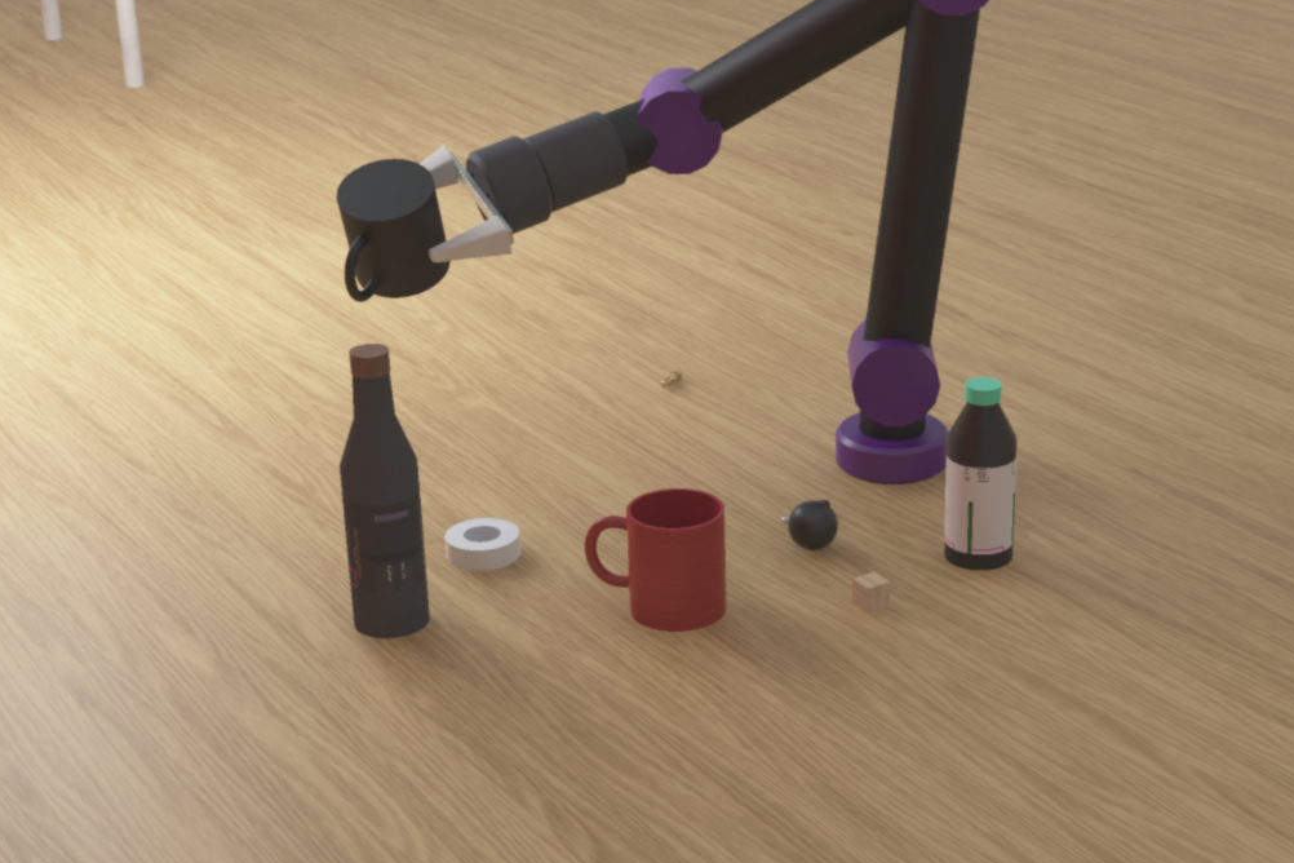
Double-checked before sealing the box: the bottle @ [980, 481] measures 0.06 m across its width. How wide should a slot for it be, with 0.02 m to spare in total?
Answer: 0.08 m
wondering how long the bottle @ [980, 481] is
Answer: 0.18 m
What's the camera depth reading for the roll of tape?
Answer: 2.01 m
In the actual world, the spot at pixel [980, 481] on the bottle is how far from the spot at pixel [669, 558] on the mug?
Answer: 0.29 m
